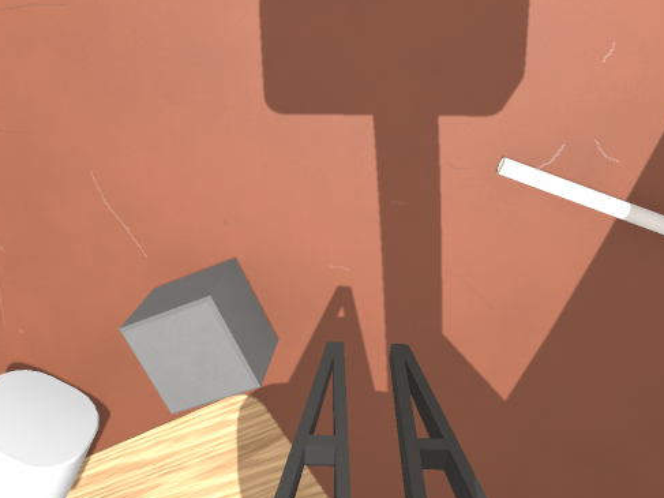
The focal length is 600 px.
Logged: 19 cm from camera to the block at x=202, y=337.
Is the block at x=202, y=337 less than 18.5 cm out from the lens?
nope
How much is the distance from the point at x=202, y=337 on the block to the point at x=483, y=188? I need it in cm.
10.2 cm
